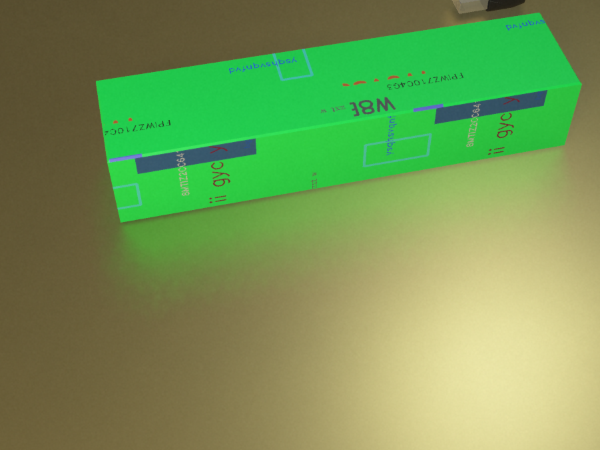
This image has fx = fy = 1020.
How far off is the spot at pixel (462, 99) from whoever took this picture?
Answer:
41.6 cm.
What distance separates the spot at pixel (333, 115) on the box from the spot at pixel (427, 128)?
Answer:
4.1 cm.
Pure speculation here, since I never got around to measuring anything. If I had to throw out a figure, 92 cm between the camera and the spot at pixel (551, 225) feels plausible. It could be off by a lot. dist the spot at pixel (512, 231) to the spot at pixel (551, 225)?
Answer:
1.7 cm.
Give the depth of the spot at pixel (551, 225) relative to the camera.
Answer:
42.4 cm.
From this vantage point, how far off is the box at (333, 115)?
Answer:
41.1 cm.
